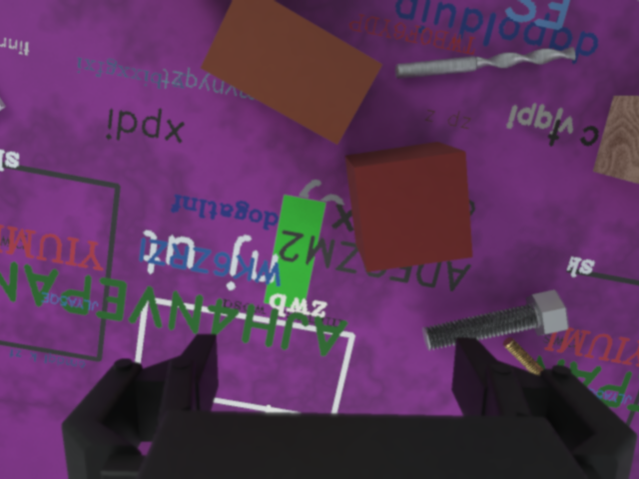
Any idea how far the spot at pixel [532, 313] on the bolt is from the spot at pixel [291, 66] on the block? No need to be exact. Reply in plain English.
Straight-line distance, the spot at pixel [532, 313] on the bolt to the spot at pixel [291, 66] on the block: 6 in.
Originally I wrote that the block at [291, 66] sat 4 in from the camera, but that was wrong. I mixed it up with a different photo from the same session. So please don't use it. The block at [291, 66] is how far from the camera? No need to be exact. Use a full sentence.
The block at [291, 66] is at a depth of 8 in.
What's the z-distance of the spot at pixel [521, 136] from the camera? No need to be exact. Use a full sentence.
Relative to the camera, the spot at pixel [521, 136] sits at a depth of 10 in.
